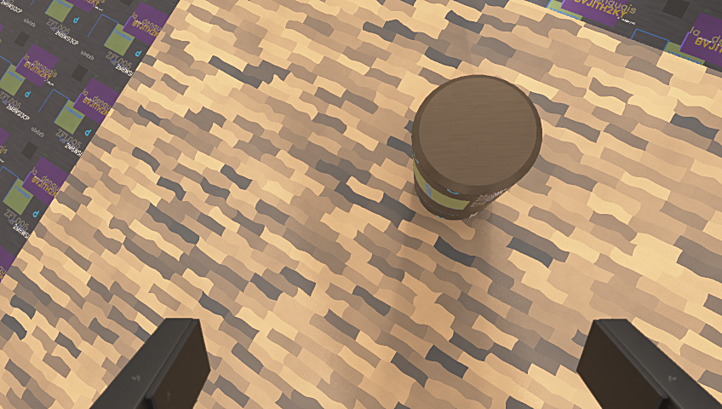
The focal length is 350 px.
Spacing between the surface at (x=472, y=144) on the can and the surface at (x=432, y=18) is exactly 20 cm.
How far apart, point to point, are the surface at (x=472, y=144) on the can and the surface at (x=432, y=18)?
Straight line: 20 cm.
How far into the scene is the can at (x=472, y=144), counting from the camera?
The depth is 17.3 cm.
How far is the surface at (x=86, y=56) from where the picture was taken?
The camera is 117.7 cm from the surface at (x=86, y=56).
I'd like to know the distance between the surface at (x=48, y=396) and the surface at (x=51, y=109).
Straight line: 123.5 cm.
